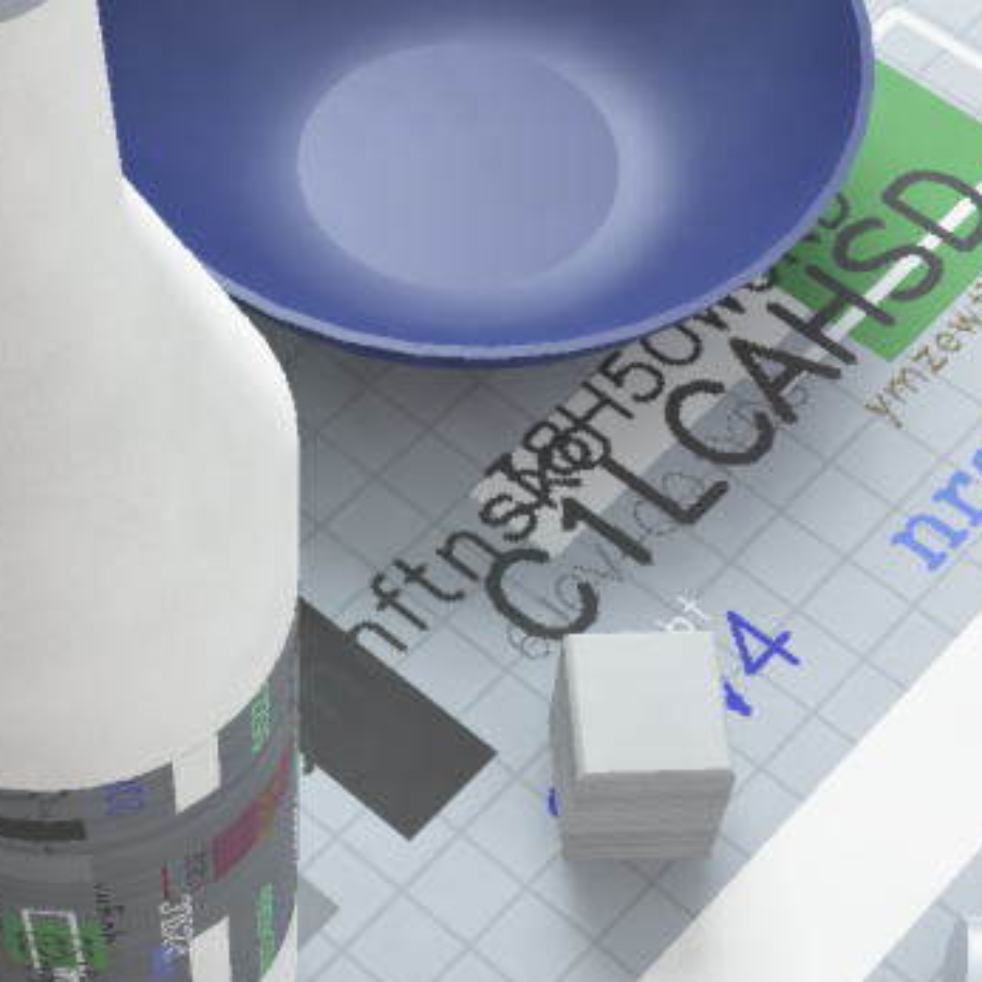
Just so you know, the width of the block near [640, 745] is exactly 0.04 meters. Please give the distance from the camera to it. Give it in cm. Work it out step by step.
True size = 4.0 cm (your figure)
Edges: (553, 749), (728, 742)
Size in pixels = √((728 − 553)² + (749 − 742)²) = 175 px
Focal length ≈ 2490 px
Depth = focal length × true size ÷ size in pixels = 2490 × 4.0 ÷ 175 = 56.9 cm
